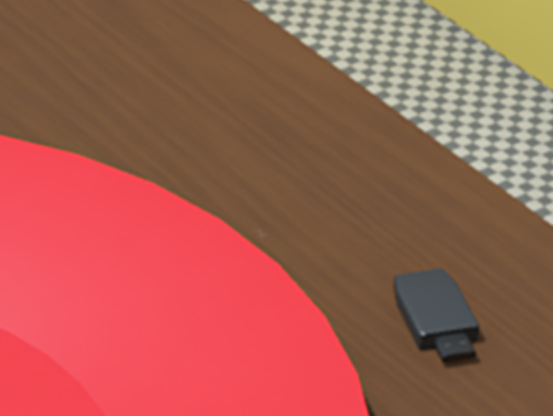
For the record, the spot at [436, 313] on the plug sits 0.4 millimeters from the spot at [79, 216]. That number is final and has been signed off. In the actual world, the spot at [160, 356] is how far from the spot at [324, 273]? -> 58 millimeters.
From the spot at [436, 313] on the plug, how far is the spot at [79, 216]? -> Roughly 86 millimeters. The 0.4 millimeters figure must have the wrong number or unit.
